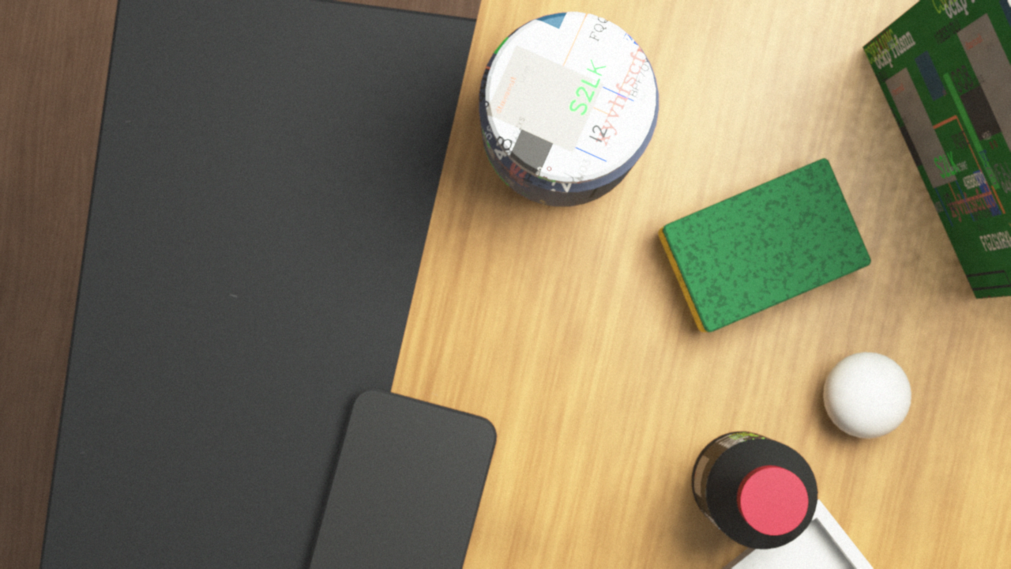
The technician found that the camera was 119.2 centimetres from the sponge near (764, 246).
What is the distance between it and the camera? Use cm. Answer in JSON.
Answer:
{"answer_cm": 119.2}
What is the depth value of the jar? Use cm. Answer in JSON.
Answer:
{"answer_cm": 107.9}
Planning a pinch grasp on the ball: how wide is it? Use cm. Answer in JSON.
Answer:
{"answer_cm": 5.8}
